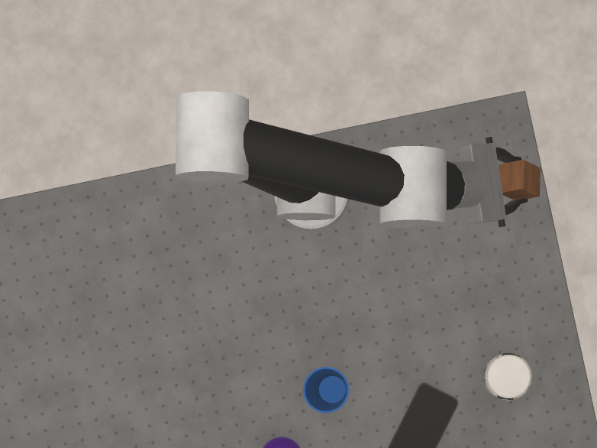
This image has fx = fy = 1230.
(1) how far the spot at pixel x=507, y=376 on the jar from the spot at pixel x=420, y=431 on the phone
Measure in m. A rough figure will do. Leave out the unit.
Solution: 0.2
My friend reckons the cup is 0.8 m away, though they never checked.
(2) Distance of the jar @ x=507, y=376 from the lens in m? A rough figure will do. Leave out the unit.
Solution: 1.8
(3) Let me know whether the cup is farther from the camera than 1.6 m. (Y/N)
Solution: Y
